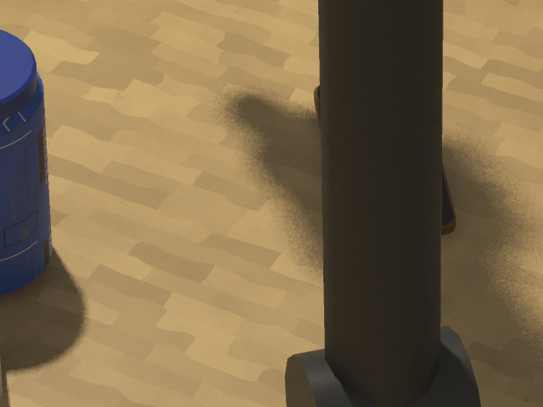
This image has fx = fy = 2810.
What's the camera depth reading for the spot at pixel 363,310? approximately 4.5 ft
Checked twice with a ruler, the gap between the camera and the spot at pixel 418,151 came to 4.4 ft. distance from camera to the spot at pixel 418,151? 4.4 ft
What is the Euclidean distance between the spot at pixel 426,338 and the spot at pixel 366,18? approximately 0.6 ft
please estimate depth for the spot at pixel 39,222 approximately 5.5 ft
